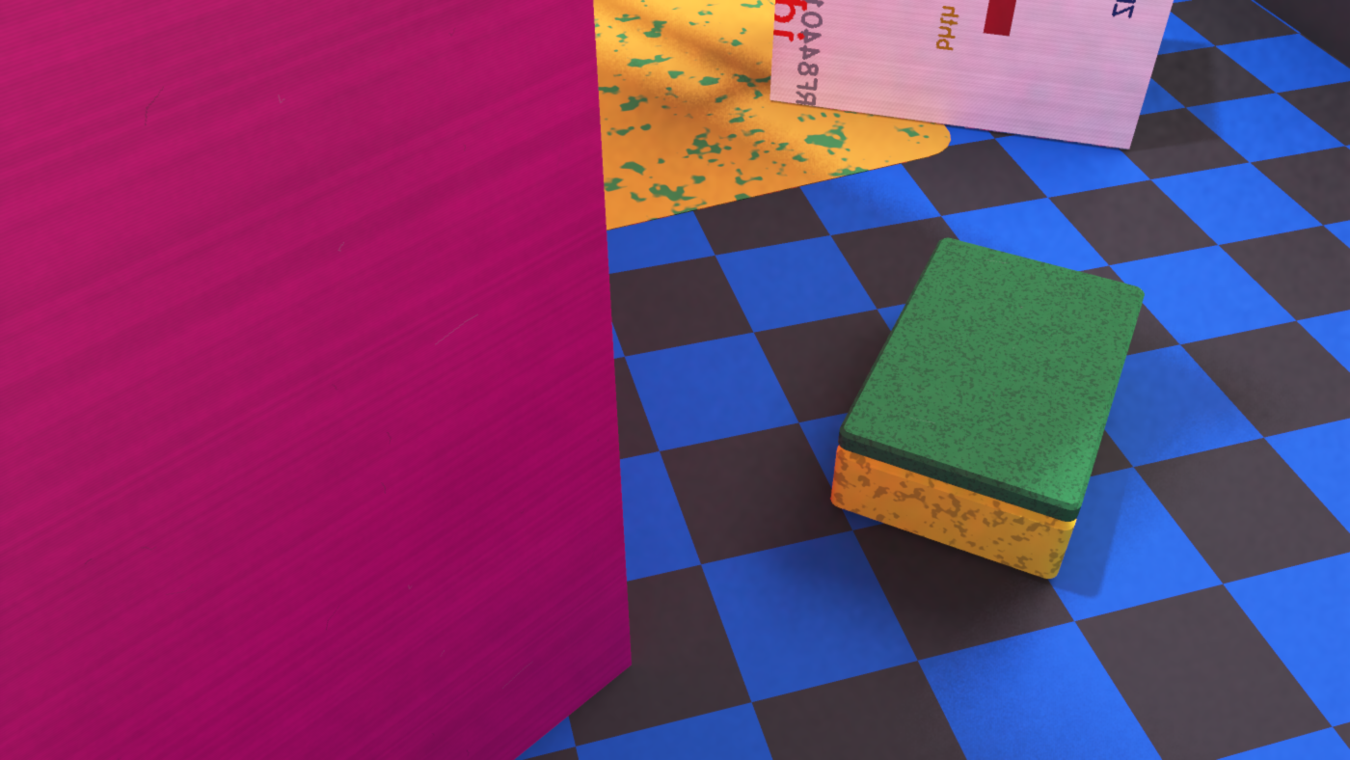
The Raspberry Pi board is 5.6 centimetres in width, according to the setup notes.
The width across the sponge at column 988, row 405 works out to 5.6 centimetres.
